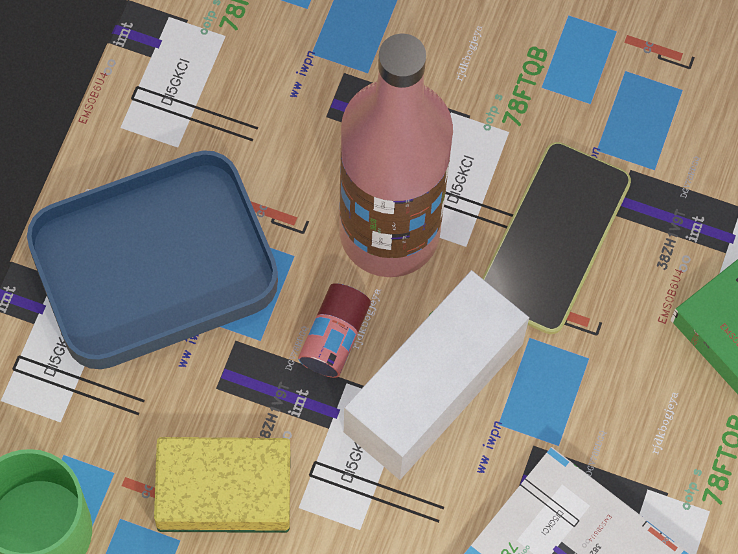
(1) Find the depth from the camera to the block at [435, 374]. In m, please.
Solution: Approximately 1.68 meters.
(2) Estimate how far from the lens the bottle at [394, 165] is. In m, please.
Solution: That's 1.59 meters.
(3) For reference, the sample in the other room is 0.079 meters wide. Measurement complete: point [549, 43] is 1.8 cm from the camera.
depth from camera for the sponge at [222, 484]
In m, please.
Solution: Approximately 1.68 meters.
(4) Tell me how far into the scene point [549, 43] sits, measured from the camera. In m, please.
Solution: About 1.84 meters, going by the photo. Is 1.8 cm a typo?
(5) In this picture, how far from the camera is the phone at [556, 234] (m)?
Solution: Its depth is about 1.78 meters.
